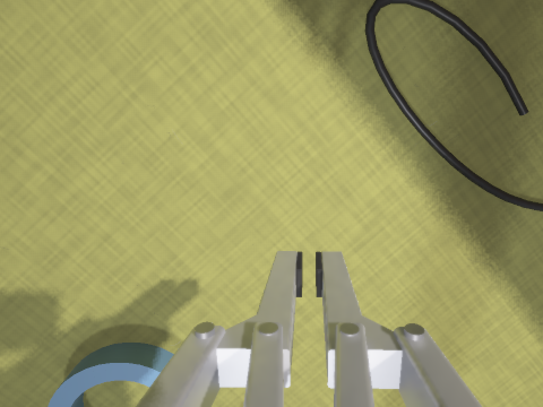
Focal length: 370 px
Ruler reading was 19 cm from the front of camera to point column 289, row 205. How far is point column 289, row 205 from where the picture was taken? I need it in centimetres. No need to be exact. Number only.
19
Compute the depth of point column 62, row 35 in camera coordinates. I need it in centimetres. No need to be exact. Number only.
17
